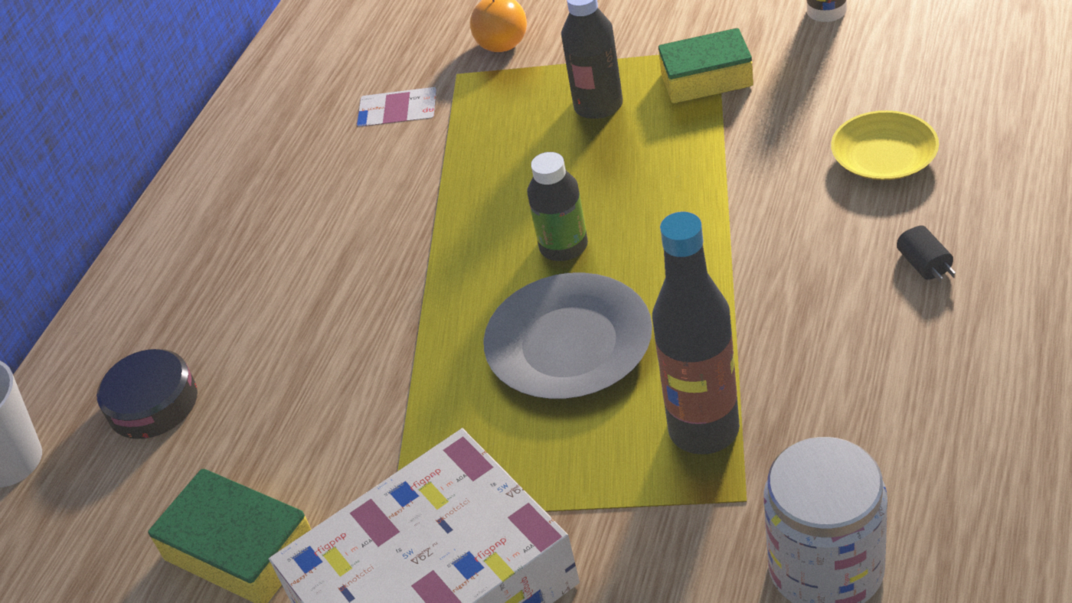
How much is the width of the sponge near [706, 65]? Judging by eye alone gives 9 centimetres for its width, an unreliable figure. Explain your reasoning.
Depth ≈ 149.5 cm
Opposite edges: (700, 36), (712, 94)
Apparent span = √((712 − 700)² + (94 − 36)²) = 59 px
Focal length ≈ 1420 px
True span = depth × apparent span ÷ focal length = 149.5 × 59 ÷ 1420 = 6.2 cm
